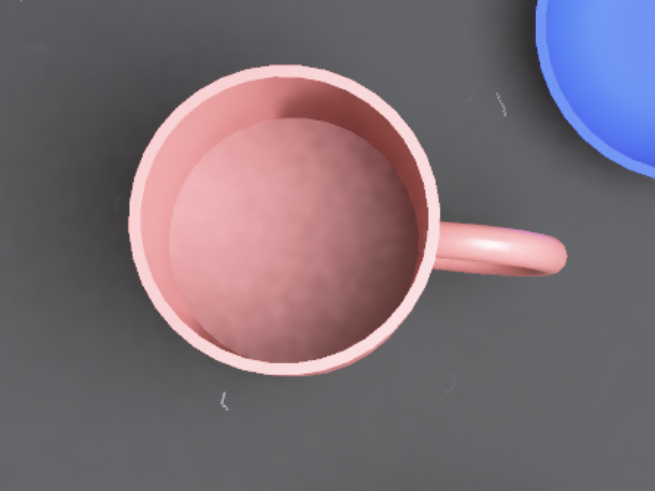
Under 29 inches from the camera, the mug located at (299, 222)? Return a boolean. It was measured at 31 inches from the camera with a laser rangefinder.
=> False.
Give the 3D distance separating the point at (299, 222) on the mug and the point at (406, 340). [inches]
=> 2 inches.
